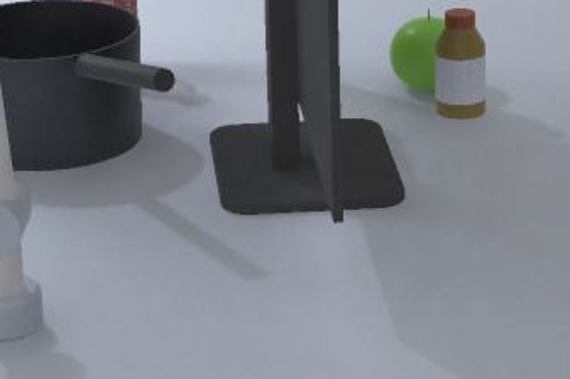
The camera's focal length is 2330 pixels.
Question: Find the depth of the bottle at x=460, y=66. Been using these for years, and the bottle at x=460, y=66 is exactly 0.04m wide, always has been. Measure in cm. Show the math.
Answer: True span = 4.0 cm (as stated)
Opposite edges: (435, 63), (484, 63)
Span in pixels = 484 − 435 = 49 px
Depth = focal length × true span ÷ span in pixels = 2330 × 4.0 ÷ 49 = 190.2 cm
